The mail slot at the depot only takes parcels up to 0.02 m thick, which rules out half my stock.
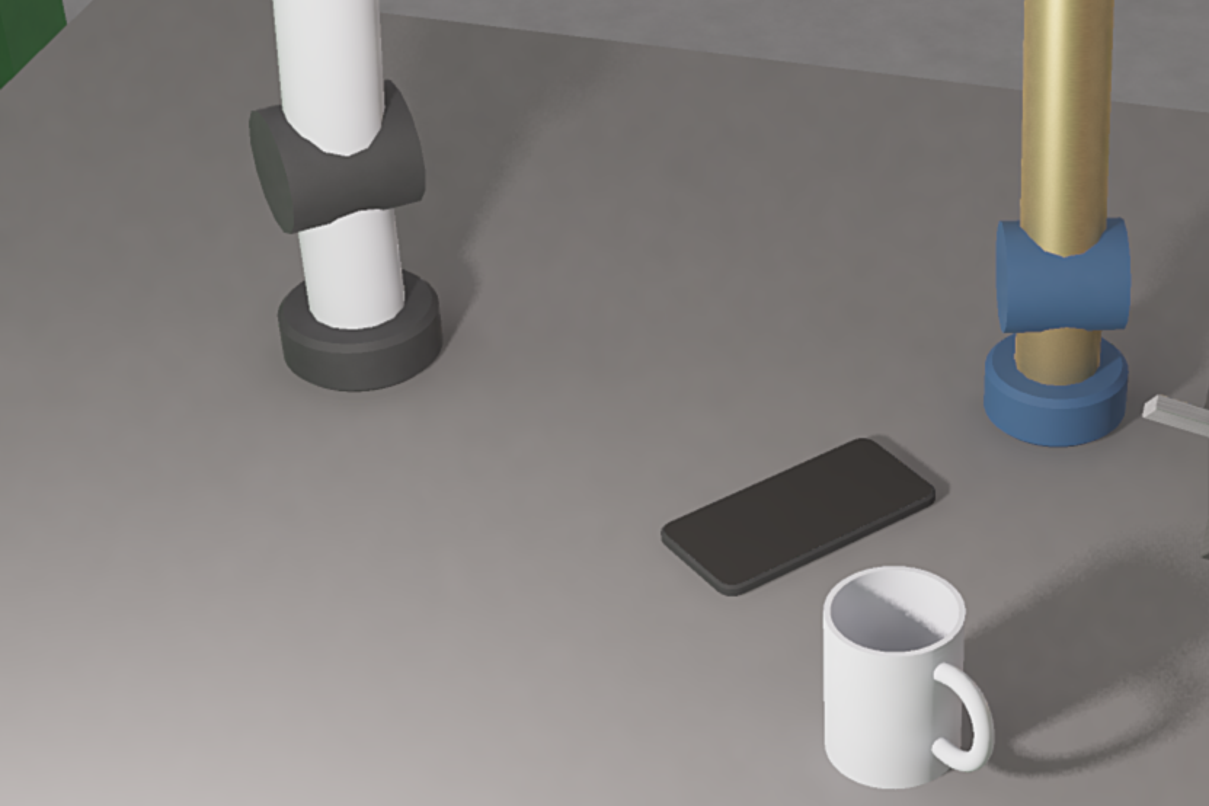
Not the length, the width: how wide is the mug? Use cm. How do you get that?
Distance from the camera ≈ 132.1 cm
Opposite edges: (826, 694), (963, 660)
Size in the image = sqrt((963 - 826)^2 + (694 - 660)^2) = 141 px
Focal length ≈ 2660 px
Real size = distance from the camera * size in the image / focal length = 132.1 * 141 / 2660 = 7.0 cm
